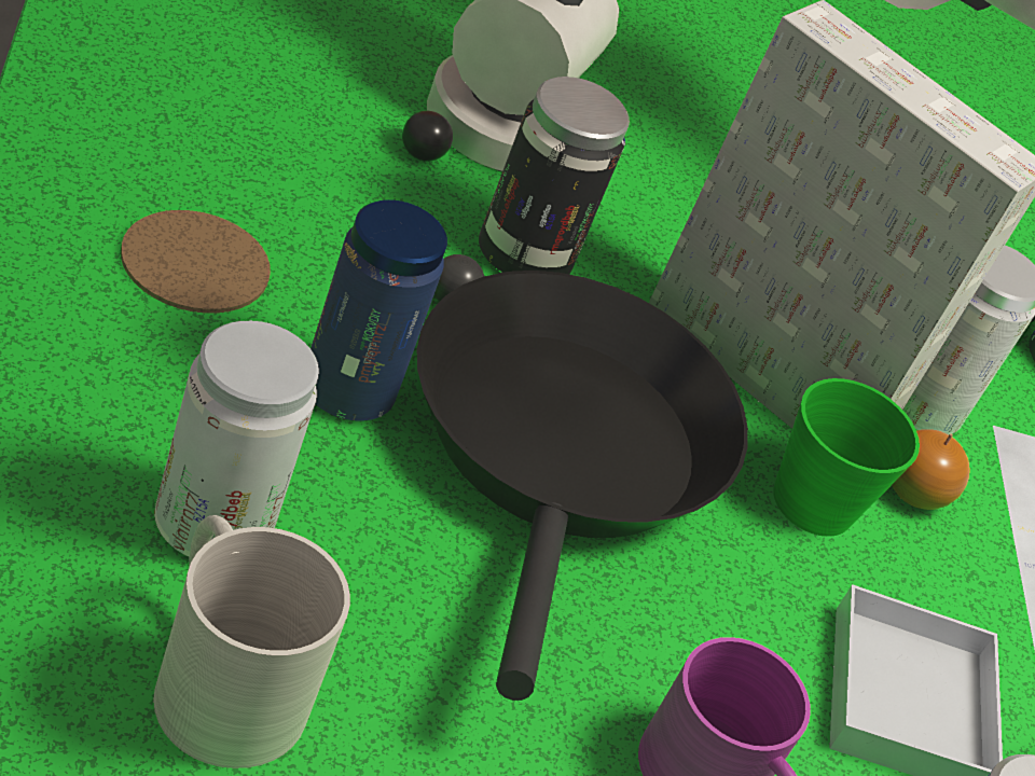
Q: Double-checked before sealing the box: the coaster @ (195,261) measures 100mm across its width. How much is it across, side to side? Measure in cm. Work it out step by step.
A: Real size ≈ 10.0 cm, as given
No estimate is needed, so the answer is 10.0 cm.
